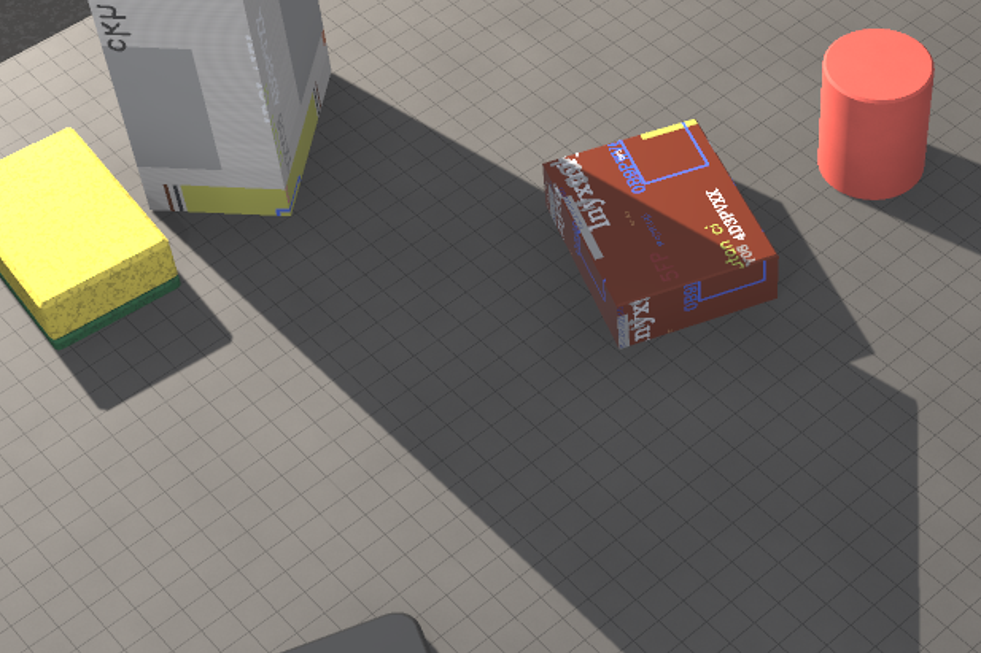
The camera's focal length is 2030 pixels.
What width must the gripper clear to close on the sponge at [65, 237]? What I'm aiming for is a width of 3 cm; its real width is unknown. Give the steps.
Depth: about 83.3 cm
Endpoints: (3, 282), (125, 189)
Size in the image = sqrt((125 - 3)^2 + (282 - 189)^2) = 153 px
Actual size = depth * size in the image / focal length = 83.3 * 153 / 2030 = 6.3 cm
